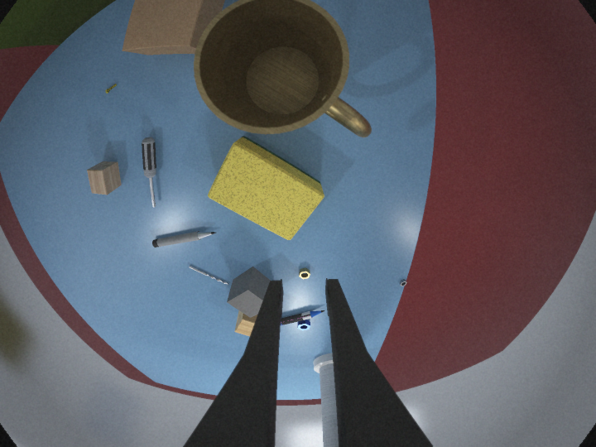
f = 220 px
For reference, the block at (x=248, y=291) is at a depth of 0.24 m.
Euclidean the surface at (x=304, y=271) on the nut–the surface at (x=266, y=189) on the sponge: 0.127 m
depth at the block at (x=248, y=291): 0.24 m
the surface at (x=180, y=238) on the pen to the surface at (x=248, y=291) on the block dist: 0.101 m
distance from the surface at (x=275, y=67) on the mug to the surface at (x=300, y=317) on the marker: 0.317 m
